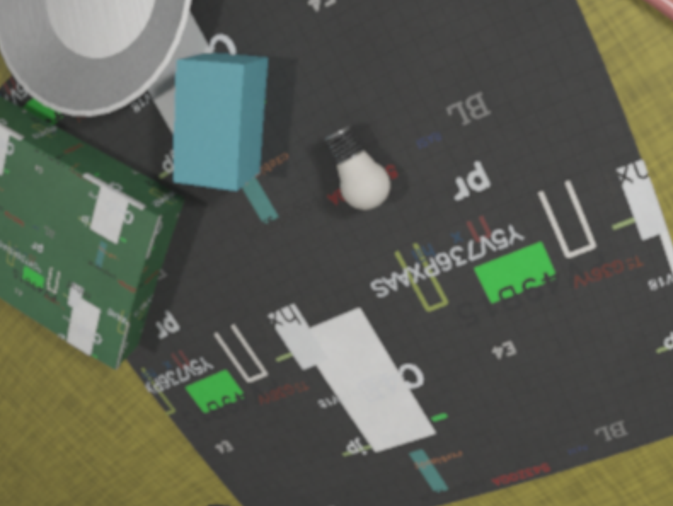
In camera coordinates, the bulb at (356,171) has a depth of 34.3 cm.
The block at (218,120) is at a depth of 33.8 cm.
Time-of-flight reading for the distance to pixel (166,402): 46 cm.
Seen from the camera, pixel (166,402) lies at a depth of 46 cm.
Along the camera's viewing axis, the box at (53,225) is 37.6 cm out.
